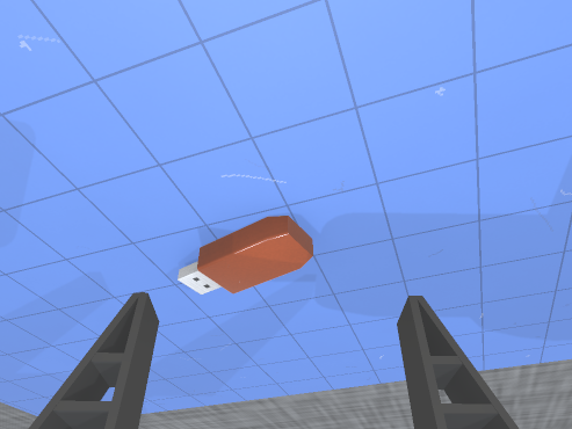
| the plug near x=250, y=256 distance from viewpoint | 5.4 inches |
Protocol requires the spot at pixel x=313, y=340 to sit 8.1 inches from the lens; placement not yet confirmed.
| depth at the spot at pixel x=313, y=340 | 8 inches |
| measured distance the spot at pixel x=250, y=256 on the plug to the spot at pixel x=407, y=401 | 7.2 inches |
